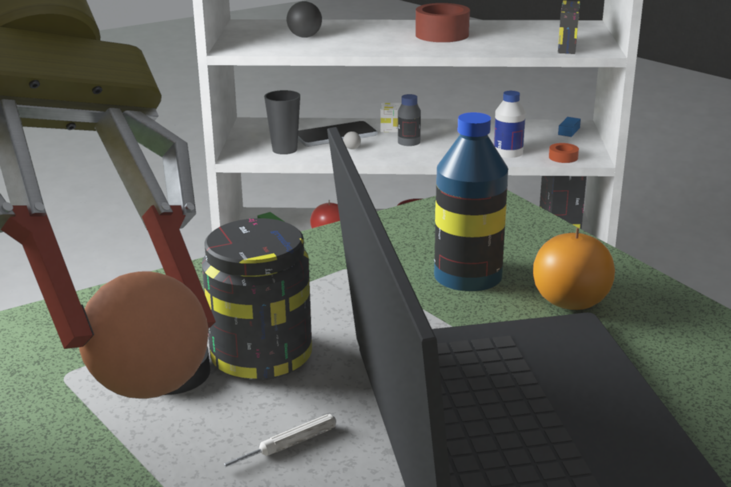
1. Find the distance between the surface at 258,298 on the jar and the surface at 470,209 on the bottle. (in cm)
about 23.9 centimetres
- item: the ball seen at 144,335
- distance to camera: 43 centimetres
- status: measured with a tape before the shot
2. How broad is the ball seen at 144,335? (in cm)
about 5 centimetres
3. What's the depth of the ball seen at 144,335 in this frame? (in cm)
43 centimetres
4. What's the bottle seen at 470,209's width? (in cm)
about 6.5 centimetres
